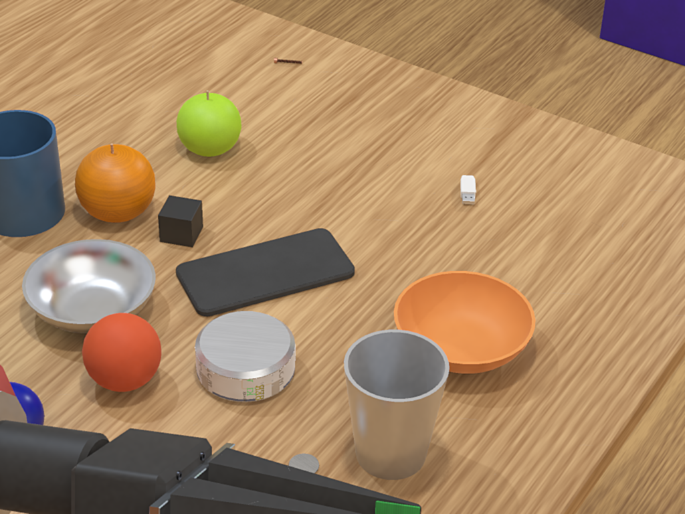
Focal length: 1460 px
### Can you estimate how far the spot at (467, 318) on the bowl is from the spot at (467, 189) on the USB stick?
~19 cm.

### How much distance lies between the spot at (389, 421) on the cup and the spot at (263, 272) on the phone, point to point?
~28.6 cm.

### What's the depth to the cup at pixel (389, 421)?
~111.4 cm.

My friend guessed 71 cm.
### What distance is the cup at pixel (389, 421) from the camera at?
~111.4 cm.

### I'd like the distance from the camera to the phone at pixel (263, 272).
~135.4 cm.

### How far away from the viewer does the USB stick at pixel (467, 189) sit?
~146 cm.

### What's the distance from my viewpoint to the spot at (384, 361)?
~117 cm.

